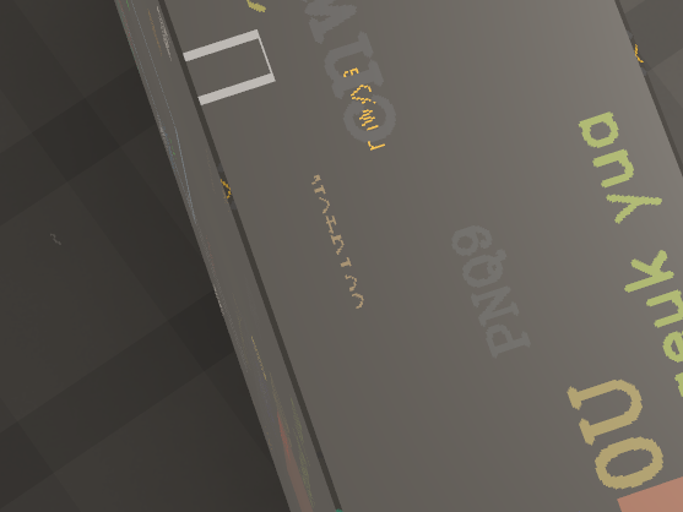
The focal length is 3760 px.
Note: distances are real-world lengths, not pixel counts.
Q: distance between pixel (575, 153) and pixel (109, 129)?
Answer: 0.184 m
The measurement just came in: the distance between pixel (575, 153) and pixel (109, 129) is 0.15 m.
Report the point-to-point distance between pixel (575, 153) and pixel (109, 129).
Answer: 0.15 m
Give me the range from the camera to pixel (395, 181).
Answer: 0.433 m
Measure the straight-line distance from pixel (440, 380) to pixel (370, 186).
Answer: 0.025 m
